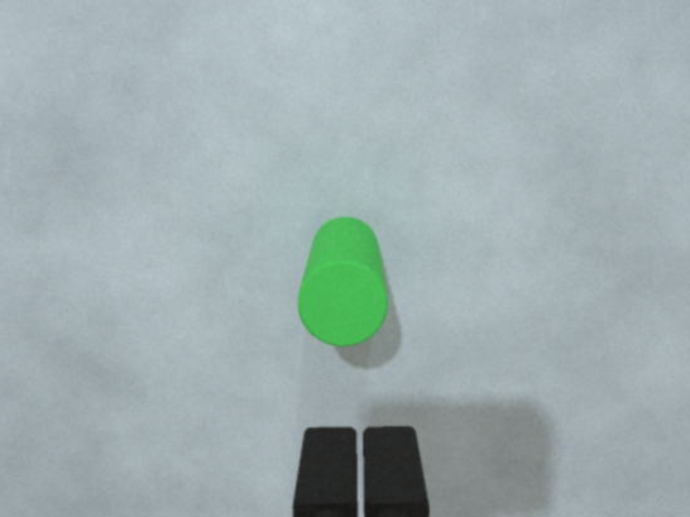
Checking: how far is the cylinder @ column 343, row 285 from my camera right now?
Roughly 8.3 inches from the viewpoint.
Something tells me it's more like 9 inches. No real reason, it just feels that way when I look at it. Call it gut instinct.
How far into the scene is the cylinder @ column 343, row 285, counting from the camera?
The depth is 8.3 inches.
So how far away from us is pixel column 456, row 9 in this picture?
Estimated at 10.4 inches.
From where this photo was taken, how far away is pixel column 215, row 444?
Its depth is about 12.3 inches.
